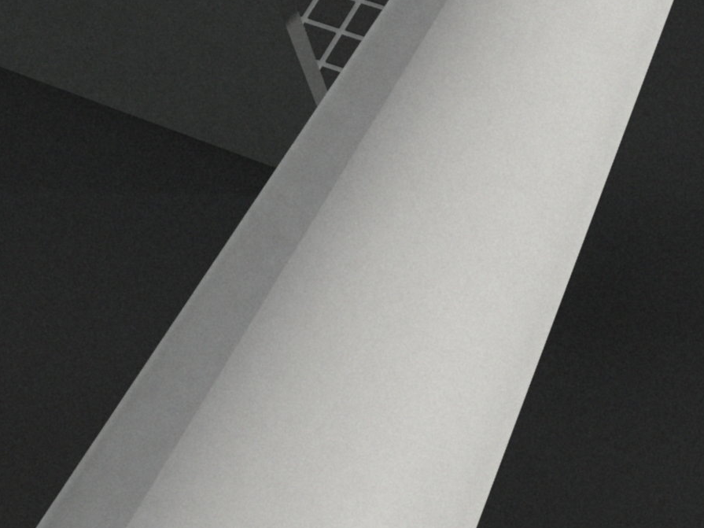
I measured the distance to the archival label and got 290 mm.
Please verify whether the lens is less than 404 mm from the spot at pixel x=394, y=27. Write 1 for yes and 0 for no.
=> 1
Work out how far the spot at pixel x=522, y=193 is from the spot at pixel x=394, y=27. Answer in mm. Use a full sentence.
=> In the real scene, the spot at pixel x=522, y=193 and the spot at pixel x=394, y=27 are separated by 49 mm, point to point.
